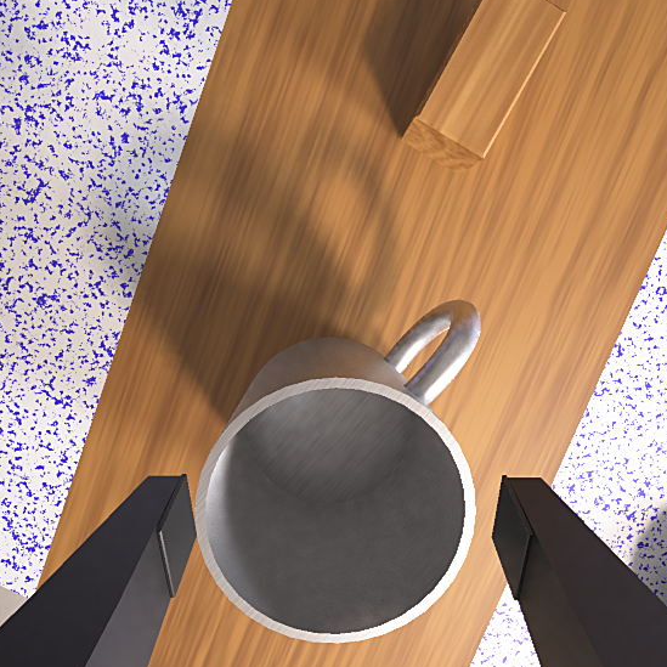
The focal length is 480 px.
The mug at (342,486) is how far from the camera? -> 0.228 meters
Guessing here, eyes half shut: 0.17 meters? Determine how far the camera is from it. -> 0.228 meters
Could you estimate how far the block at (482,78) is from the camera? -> 0.179 meters
